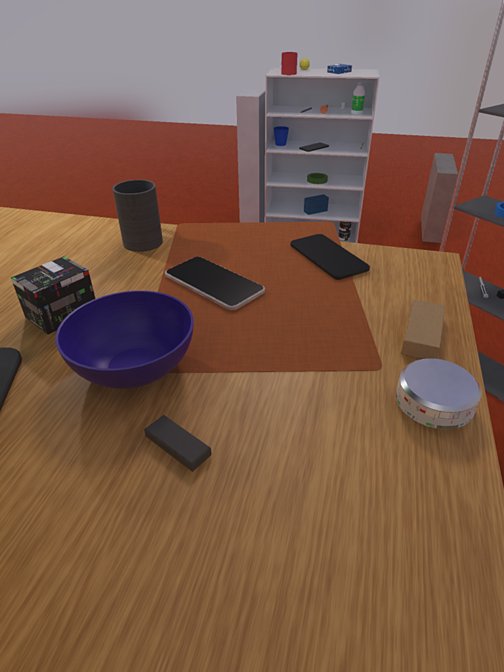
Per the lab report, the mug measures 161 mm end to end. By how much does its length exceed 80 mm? Going by the figure you gave, it's 81 mm.
